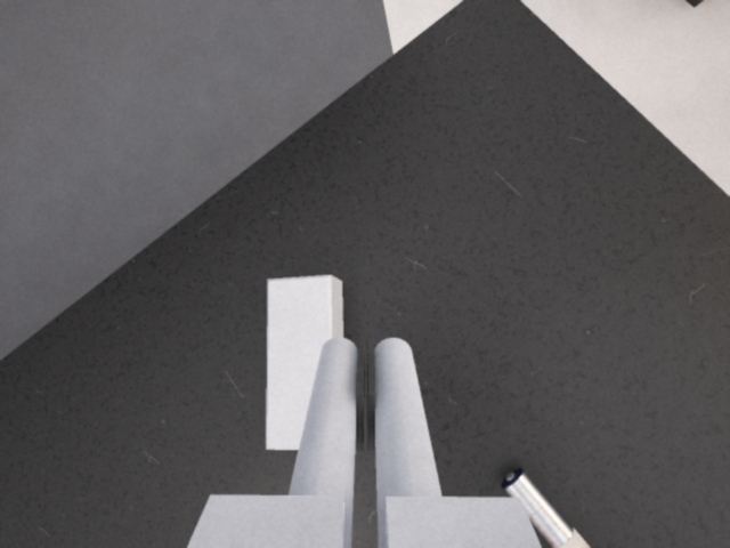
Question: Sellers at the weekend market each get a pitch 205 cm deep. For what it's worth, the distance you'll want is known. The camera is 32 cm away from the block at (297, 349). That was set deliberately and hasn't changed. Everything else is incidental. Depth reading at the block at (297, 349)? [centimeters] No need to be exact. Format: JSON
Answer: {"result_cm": 32}

